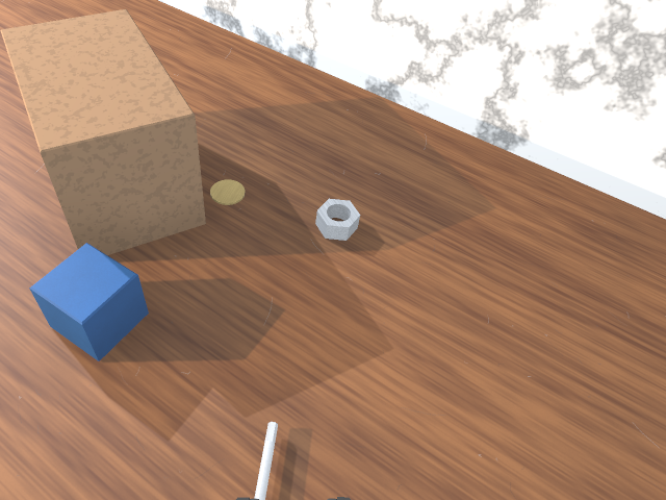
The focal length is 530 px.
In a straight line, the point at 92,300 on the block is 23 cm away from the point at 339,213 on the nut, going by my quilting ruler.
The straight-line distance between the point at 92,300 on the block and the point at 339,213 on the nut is 23 cm.
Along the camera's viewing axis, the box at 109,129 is 36 cm out.
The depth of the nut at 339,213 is 48 cm.
